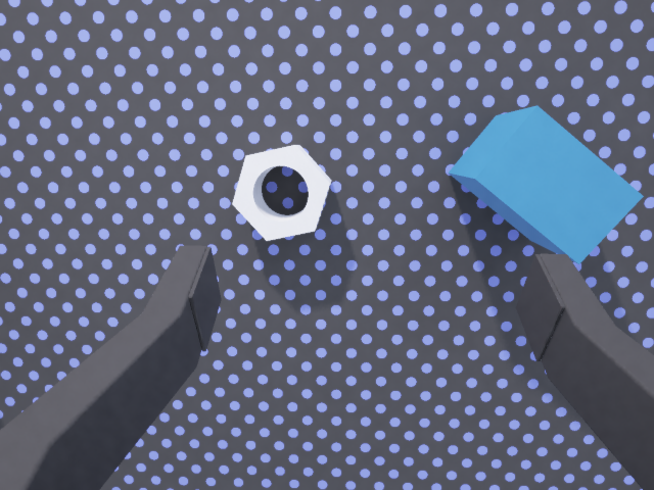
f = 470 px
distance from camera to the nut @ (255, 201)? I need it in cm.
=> 20.9
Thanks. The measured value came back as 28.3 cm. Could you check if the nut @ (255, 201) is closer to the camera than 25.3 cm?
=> No.
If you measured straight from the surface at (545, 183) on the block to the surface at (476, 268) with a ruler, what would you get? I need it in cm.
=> 9
